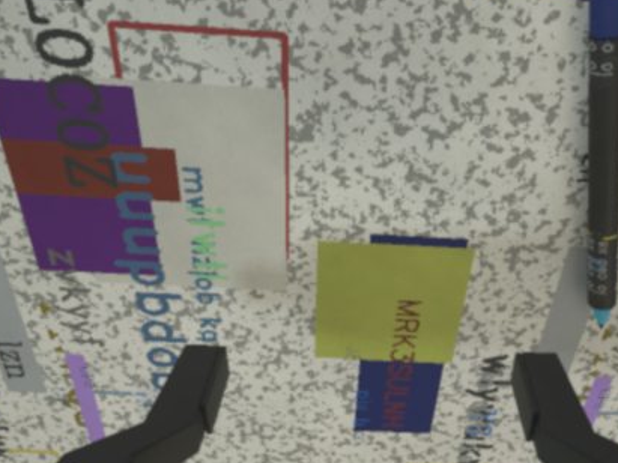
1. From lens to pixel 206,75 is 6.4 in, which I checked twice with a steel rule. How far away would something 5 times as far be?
32 in
